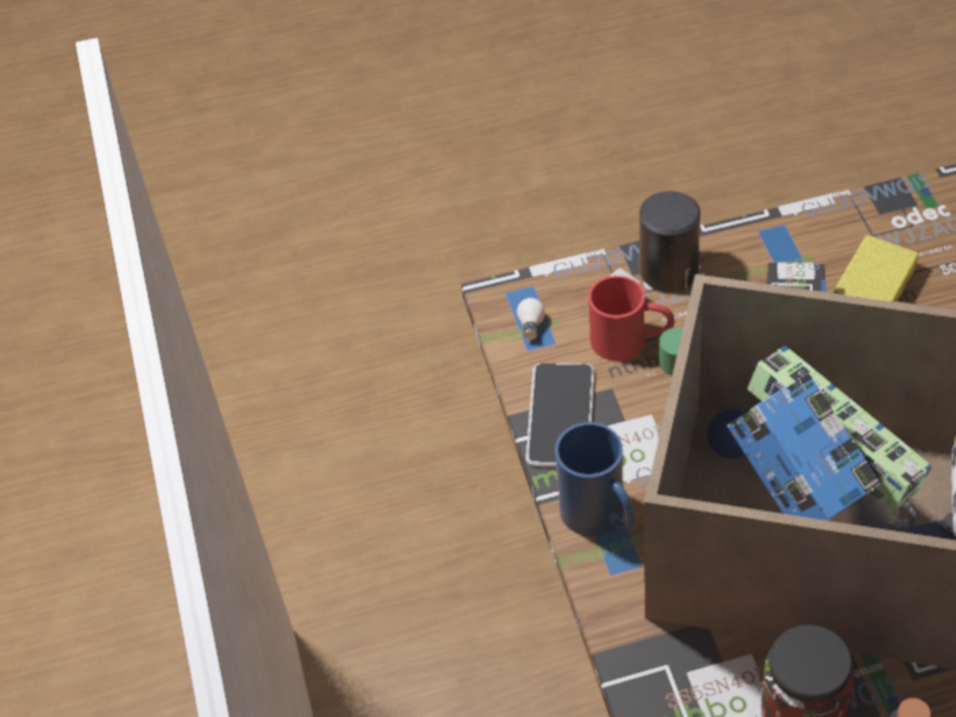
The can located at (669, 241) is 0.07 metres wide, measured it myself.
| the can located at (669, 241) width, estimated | 0.07 metres |
